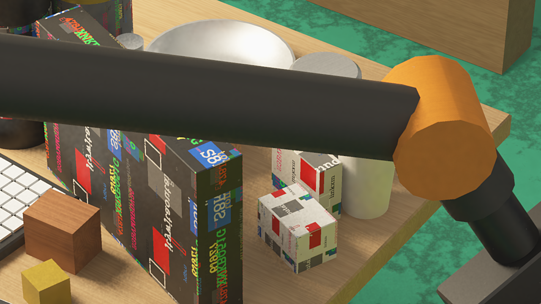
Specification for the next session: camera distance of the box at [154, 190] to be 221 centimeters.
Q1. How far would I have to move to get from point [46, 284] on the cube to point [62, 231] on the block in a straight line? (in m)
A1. 0.06 m

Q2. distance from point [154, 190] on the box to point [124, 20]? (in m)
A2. 0.27 m

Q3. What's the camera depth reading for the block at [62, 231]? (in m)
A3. 1.88 m

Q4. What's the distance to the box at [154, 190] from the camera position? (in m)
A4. 1.83 m

